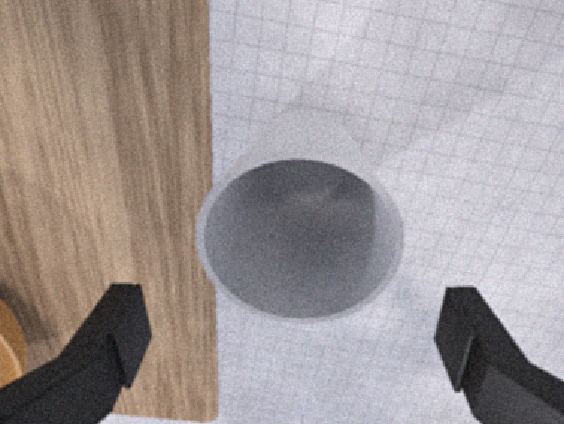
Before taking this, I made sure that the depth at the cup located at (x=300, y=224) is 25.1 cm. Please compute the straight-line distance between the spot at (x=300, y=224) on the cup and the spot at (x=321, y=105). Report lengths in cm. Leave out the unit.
7
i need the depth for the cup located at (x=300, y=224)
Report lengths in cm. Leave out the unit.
25.1
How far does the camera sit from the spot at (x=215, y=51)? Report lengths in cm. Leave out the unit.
23.4
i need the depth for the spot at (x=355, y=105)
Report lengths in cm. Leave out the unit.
24.2
